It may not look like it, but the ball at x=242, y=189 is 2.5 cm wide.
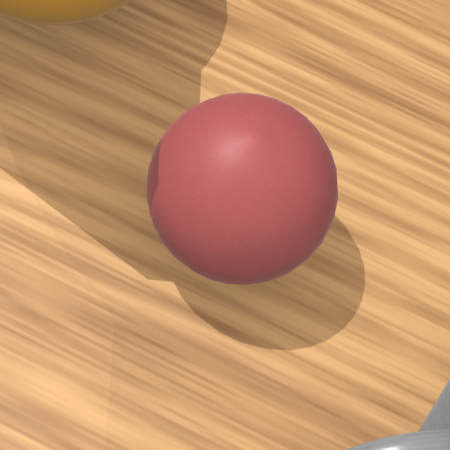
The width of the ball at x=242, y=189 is 2.5 cm.
